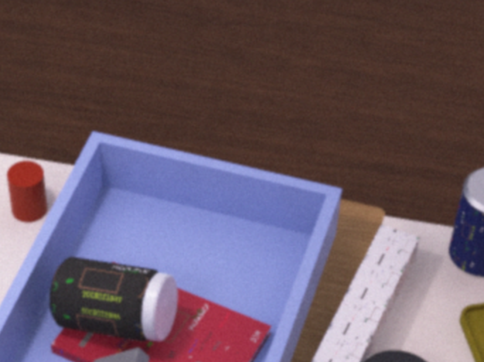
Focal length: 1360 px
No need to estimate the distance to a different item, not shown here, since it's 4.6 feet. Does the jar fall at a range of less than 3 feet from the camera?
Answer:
no
